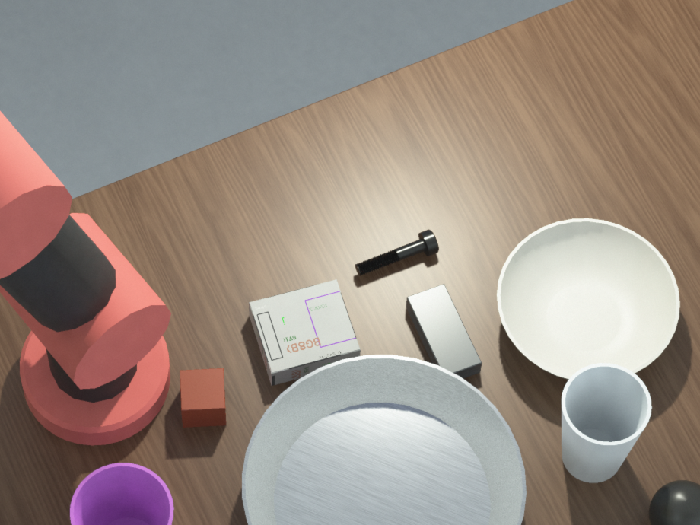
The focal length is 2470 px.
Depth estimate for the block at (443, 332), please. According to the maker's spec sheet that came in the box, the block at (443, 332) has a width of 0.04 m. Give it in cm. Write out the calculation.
Actual span = 4.0 cm (your figure)
Endpoints: (423, 344), (463, 325)
Span in the image = sqrt((463 - 423)^2 + (344 - 325)^2) = 44 px
Distance from the camera = focal length * actual span / span in the image = 2470 * 4.0 / 44 = 224.5 cm
